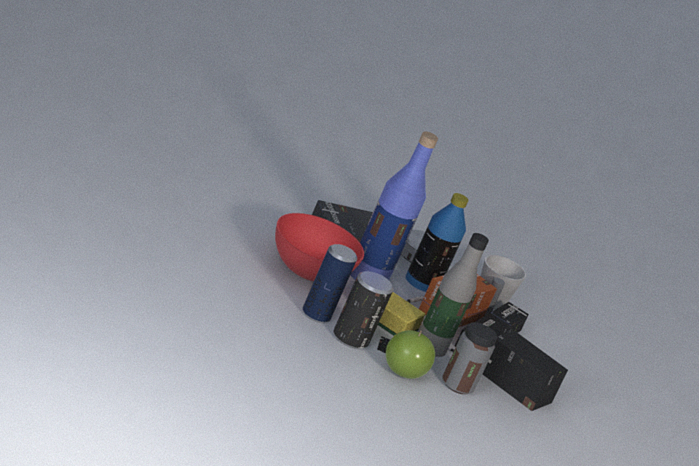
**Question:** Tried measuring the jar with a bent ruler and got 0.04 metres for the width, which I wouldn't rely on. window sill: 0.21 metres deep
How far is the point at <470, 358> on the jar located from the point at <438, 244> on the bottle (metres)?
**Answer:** 0.34

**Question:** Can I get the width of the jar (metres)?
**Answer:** 0.06

